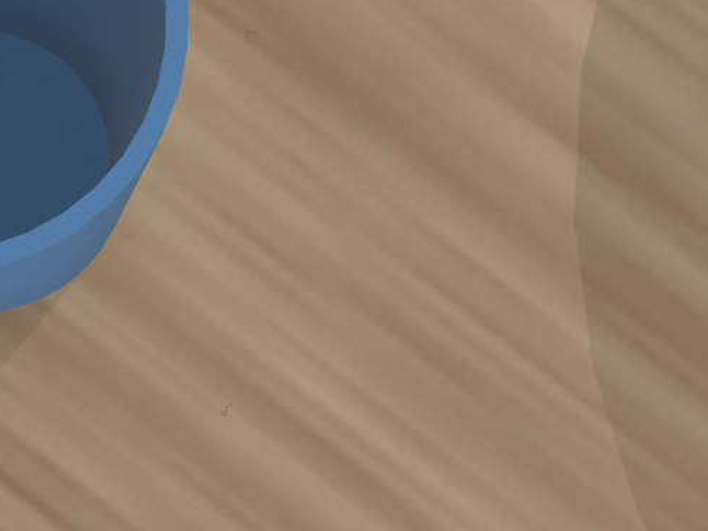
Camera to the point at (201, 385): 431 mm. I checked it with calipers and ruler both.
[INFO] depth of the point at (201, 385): 431 mm
